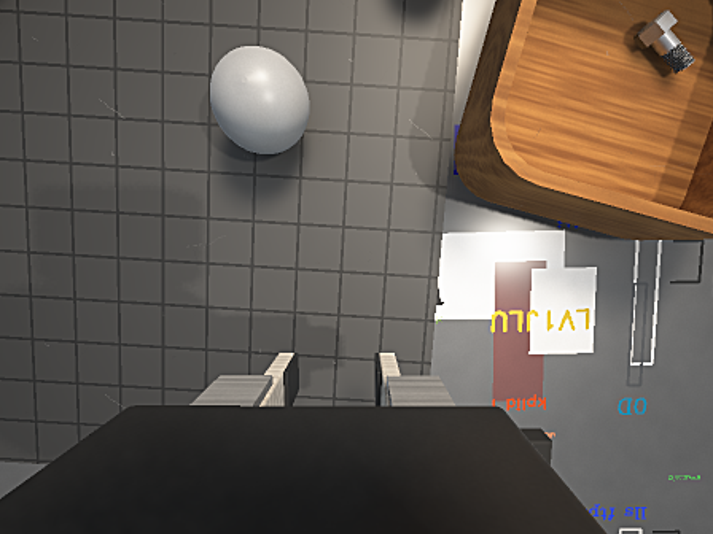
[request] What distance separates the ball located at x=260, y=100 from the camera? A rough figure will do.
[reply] The ball located at x=260, y=100 sits about 13 centimeters away.
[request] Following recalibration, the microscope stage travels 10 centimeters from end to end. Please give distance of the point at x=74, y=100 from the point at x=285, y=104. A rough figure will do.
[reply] Roughly 12 centimeters in a straight line.
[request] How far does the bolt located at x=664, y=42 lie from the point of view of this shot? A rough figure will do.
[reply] I'd say 15 centimeters.
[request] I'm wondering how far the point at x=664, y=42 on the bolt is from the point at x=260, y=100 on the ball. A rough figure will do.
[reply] Approximately 19 centimeters.
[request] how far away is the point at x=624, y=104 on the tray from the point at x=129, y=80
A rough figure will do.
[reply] Around 25 centimeters.
